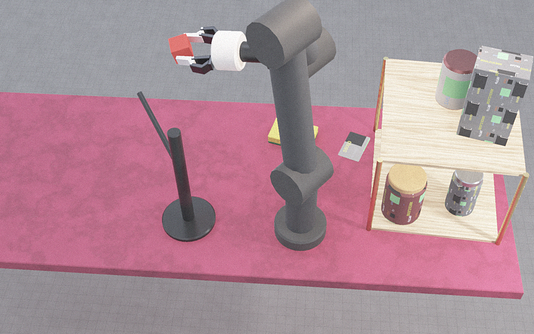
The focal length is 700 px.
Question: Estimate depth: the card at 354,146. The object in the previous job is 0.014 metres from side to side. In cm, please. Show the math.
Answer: Physical span ≈ 5.2 cm
Edges: (344, 141), (363, 151)
Apparent span = sqrt((363 - 344)^2 + (151 - 141)^2) = 21 px
Distance from the camera = focal length * physical span / apparent span = 700 * 5.2 / 21 = 173.3 cm
